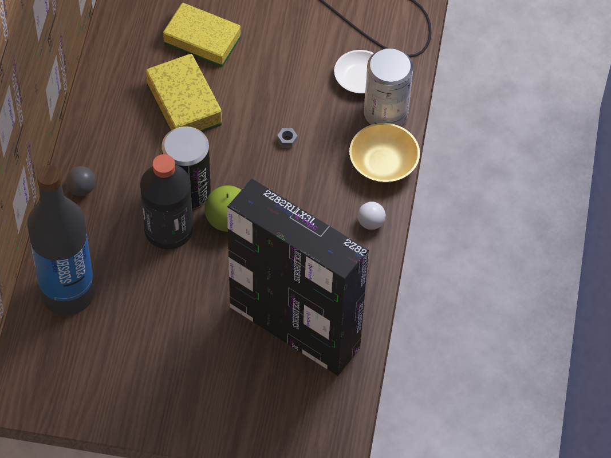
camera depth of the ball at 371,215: 2.9 m
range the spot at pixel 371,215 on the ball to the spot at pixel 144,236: 0.33 m
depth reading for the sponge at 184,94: 3 m
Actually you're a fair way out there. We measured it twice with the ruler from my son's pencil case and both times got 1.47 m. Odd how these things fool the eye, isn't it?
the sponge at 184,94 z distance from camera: 1.47 m
